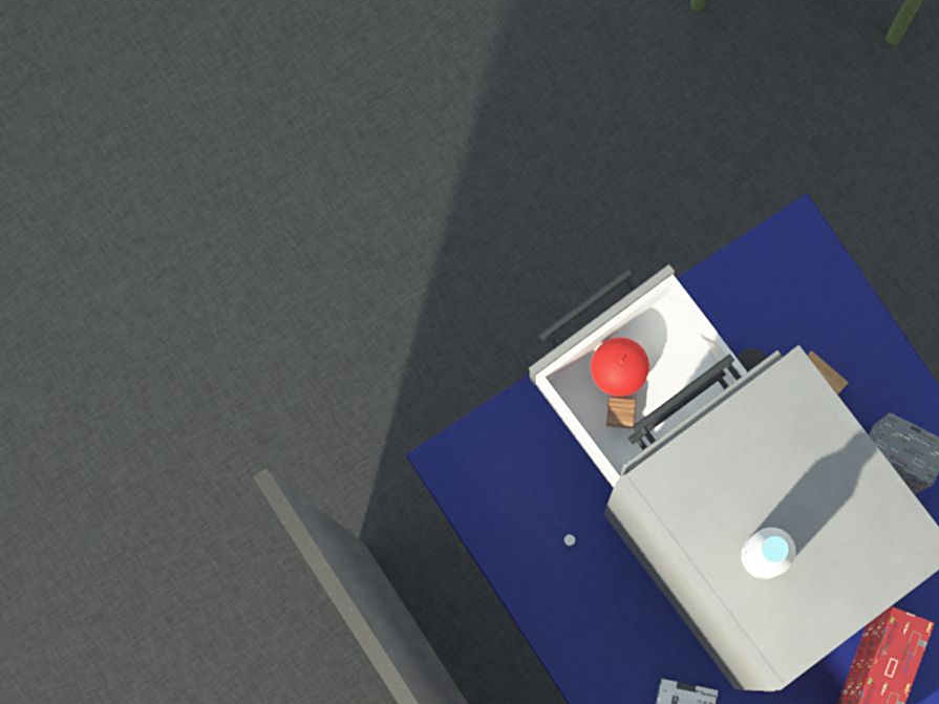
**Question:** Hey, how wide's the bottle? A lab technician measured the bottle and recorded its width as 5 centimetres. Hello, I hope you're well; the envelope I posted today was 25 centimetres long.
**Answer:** 5 centimetres

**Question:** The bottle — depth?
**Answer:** 237 centimetres

